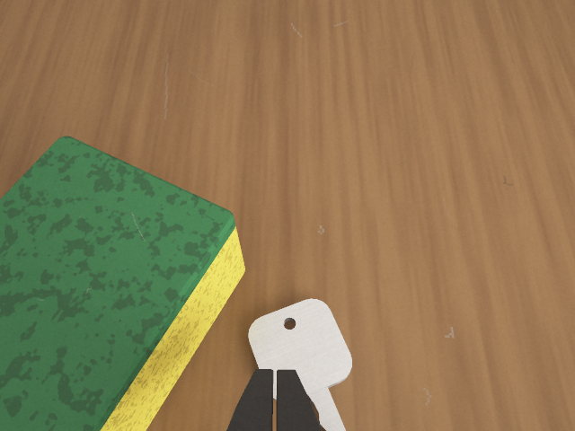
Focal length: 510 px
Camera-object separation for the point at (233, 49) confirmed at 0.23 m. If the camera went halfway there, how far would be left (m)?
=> 0.115 m
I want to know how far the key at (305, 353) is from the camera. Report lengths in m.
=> 0.158 m
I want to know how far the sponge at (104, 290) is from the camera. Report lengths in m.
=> 0.132 m
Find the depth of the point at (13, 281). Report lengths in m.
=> 0.134 m
